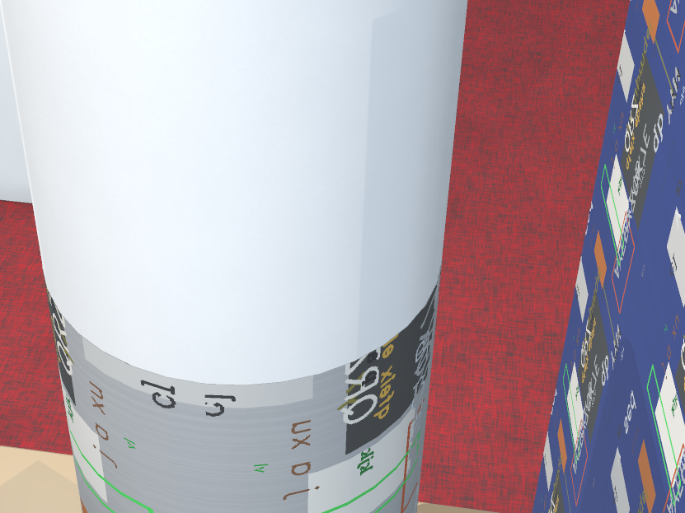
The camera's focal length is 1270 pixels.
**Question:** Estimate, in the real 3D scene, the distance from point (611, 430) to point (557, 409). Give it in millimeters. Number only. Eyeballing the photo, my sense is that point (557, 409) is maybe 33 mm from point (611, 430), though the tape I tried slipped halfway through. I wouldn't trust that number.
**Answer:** 60

